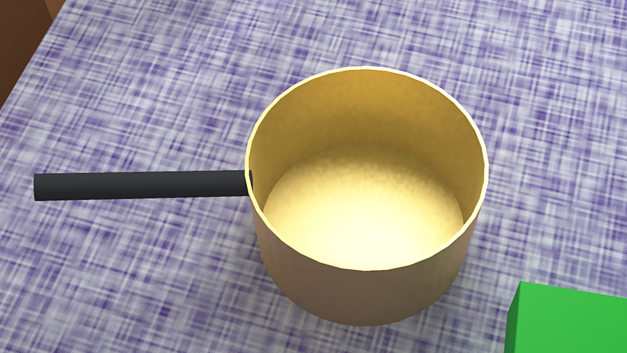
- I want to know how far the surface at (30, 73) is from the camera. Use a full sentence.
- Measured from the camera, the surface at (30, 73) is 957 mm away.
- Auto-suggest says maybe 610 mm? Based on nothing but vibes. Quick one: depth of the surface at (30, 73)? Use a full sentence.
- The surface at (30, 73) has a depth from the camera of 957 mm.
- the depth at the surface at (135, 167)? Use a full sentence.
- The camera is separated from the surface at (135, 167) by 892 mm.
